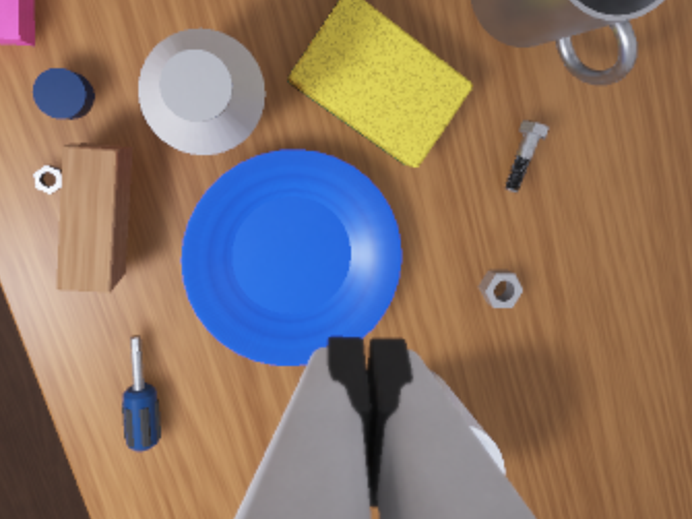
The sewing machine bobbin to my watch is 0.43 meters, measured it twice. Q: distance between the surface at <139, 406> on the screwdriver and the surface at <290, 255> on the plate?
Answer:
0.14 meters.
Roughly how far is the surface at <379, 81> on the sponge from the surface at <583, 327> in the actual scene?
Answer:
0.26 meters.
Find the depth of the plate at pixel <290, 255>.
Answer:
0.41 meters.
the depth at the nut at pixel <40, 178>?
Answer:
0.36 meters.
